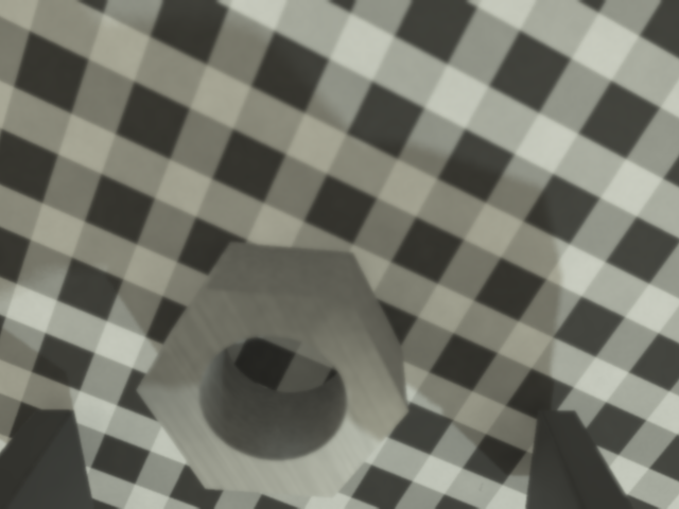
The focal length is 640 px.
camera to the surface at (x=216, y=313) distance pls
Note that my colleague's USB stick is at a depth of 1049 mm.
100 mm
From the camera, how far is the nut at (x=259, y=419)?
119 mm
